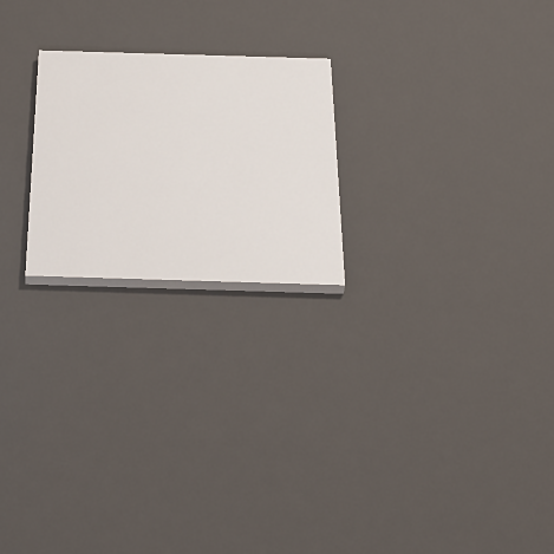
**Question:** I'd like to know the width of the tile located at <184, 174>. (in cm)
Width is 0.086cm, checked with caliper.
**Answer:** About 10.3cm, going by the photo. Is 0.086cm a typo?

